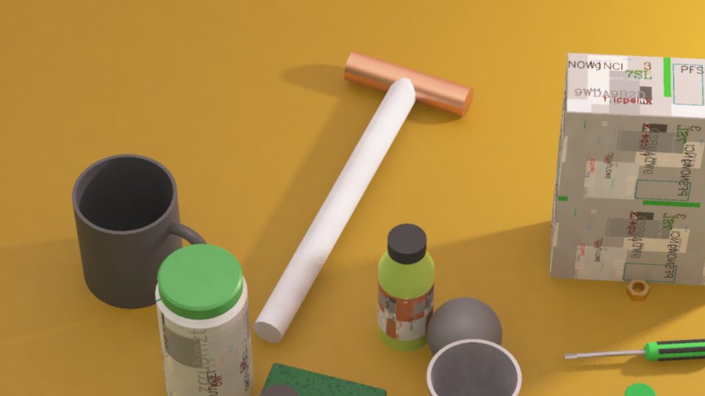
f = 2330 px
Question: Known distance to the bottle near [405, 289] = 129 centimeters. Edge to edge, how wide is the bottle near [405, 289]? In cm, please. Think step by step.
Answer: Depth = 129.0 cm (given)
Edges: (378, 287), (433, 287)
Apparent size = 433 - 378 = 55 px
True size = depth × apparent size / focal length = 129.0 × 55 / 2330 = 3.0 cm
